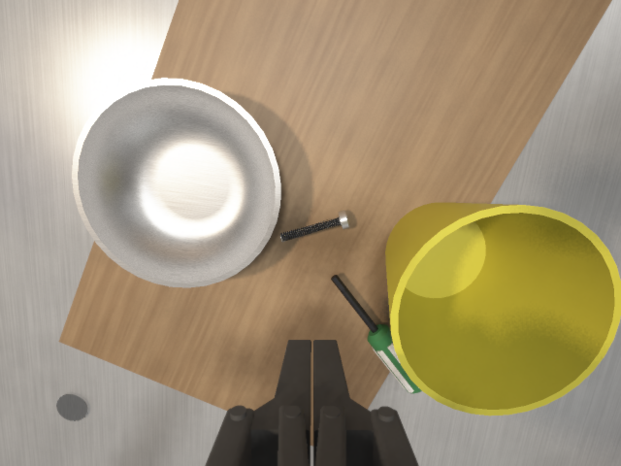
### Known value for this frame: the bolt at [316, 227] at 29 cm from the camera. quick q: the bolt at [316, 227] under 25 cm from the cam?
nope

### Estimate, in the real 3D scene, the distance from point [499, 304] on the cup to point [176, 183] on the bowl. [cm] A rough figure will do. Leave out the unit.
25

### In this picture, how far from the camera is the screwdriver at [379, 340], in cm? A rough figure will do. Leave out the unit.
30

